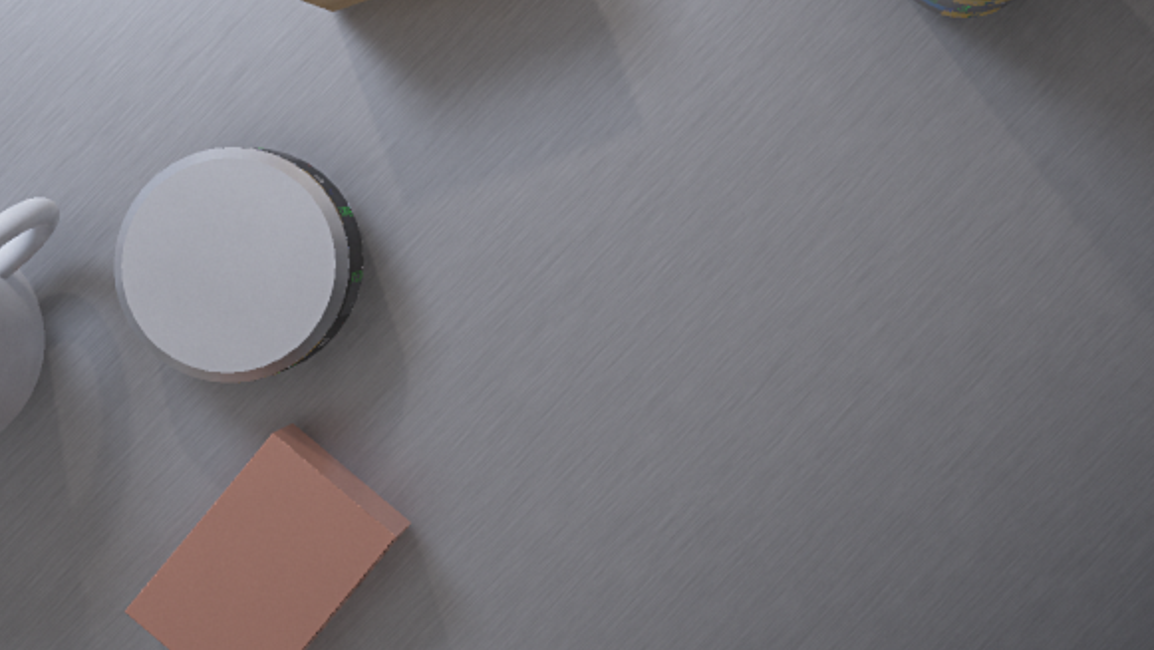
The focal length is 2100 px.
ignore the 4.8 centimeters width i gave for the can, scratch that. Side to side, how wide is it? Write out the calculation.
Depth ≈ 76.0 cm
Edges: (114, 265), (362, 265)
Size in pixels = 362 - 114 = 248 px
Real size = depth · size in pixels / focal length = 76.0 · 248 / 2100 = 9.0 cm
